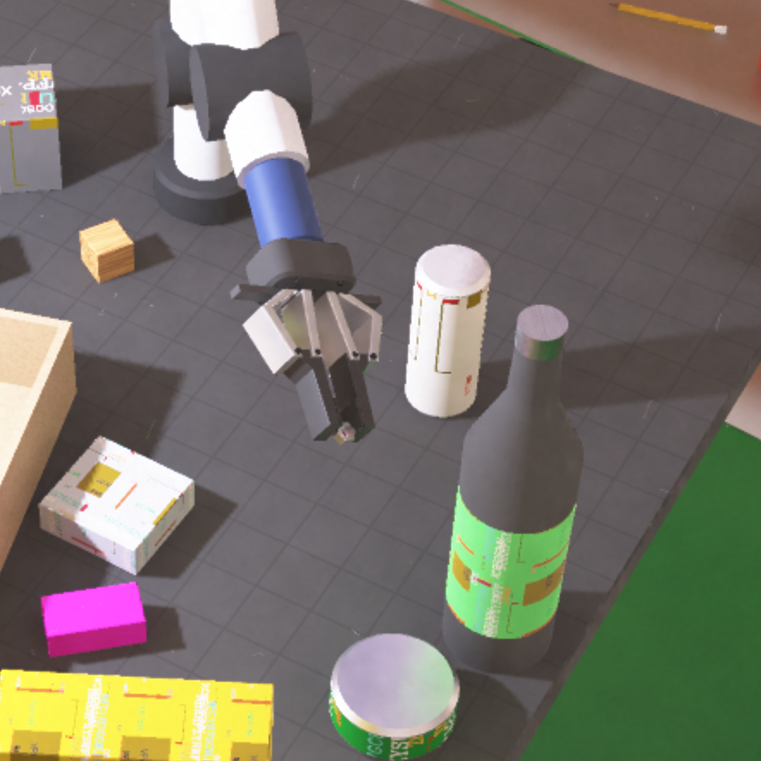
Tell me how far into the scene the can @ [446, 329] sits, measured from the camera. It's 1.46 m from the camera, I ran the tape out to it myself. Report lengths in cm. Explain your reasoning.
Distance from the camera = 146.0 cm, as given
So the depth is 146.0 cm.
